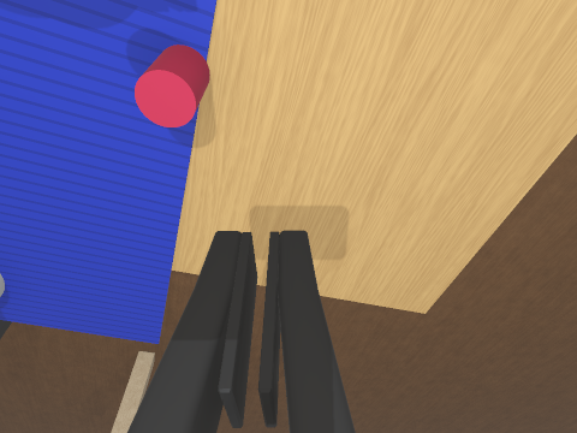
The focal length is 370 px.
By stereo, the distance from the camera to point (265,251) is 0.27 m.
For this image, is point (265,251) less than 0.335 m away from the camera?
Yes
